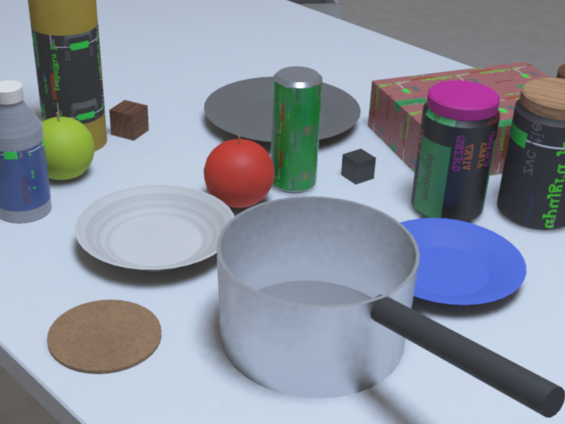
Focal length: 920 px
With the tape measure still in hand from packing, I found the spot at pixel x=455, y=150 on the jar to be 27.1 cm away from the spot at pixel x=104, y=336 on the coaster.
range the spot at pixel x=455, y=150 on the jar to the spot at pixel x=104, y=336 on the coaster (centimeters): 27.1
